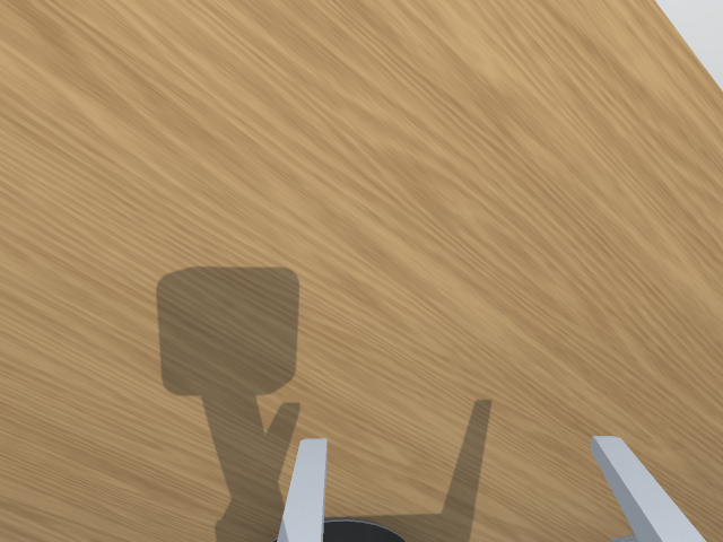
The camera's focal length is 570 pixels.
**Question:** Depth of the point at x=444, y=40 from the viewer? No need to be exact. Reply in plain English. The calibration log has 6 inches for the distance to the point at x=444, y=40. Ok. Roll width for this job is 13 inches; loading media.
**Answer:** It's 6 inches.

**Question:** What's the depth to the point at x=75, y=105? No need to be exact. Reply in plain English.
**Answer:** 6 inches from the camera.

